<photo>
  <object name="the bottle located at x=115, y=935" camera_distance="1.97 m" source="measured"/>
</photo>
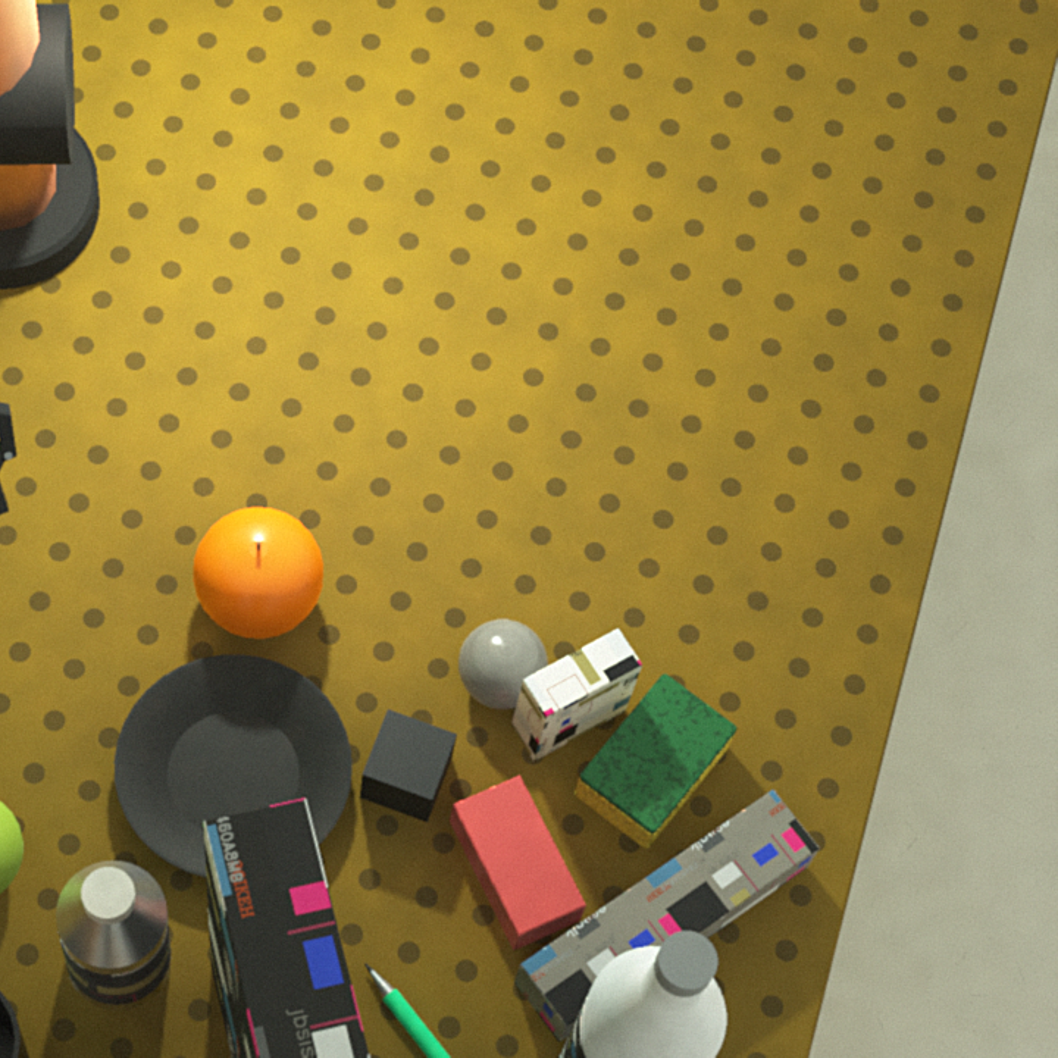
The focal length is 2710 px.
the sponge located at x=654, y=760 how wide 0.08 m
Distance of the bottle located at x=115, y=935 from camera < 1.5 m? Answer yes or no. no
